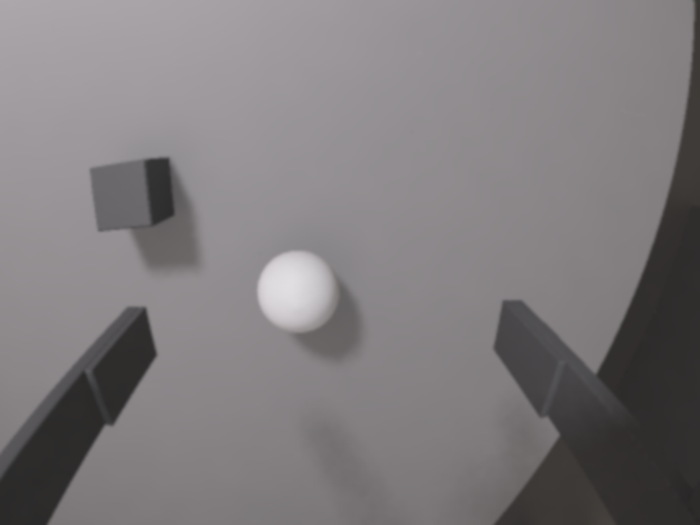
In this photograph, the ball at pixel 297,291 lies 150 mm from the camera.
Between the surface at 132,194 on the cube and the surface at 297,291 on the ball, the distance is 80 mm.
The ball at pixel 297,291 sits 150 mm from the camera.
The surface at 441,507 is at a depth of 246 mm.
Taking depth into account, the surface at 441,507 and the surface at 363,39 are 307 mm apart.
